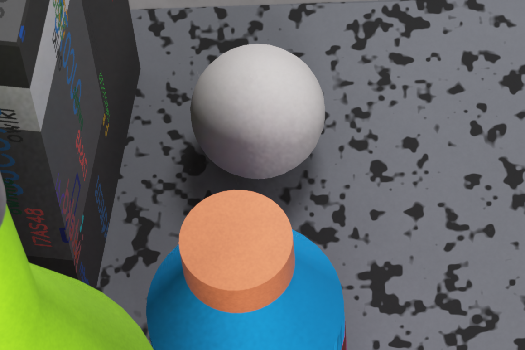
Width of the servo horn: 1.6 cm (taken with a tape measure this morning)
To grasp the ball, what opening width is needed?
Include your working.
Depth ≈ 80.7 cm
Edge pixels: (191, 118), (324, 104)
Span in the image = √((324 − 191)² + (118 − 104)²) = 134 px
Focal length ≈ 2570 px
Physical span = depth × span in the image ÷ focal length = 80.7 × 134 ÷ 2570 = 4.2 cm
